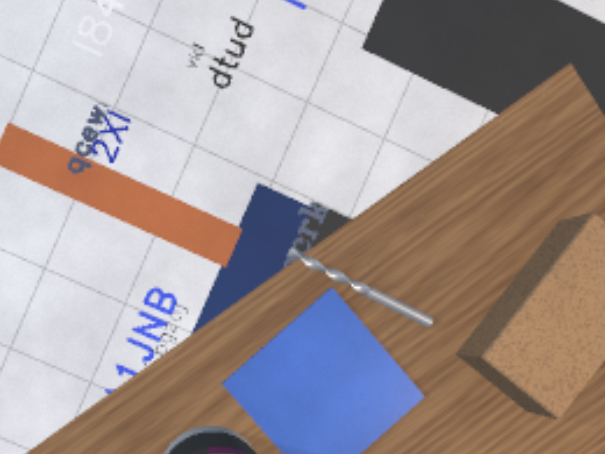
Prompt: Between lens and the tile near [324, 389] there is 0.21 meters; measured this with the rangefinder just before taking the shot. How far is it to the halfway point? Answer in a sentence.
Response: It works out to 0.105 meters.

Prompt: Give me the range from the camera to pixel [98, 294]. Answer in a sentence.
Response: The distance from the camera to pixel [98, 294] is 0.202 meters.

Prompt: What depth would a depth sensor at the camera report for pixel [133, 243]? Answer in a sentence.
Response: Measured from the camera, pixel [133, 243] is 0.206 meters away.

